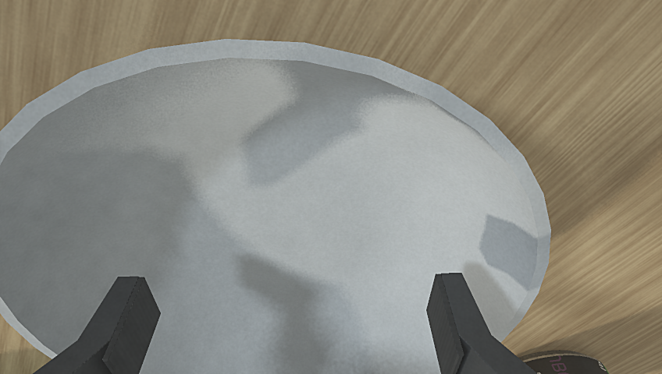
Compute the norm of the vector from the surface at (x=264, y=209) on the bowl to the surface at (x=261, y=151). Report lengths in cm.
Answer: 2.2
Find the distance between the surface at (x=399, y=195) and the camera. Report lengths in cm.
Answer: 12.5
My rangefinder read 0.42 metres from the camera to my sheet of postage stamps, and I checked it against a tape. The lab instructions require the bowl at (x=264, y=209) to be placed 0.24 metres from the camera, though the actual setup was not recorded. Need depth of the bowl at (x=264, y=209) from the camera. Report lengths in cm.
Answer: 12.7
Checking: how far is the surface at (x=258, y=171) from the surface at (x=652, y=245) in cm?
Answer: 15.1
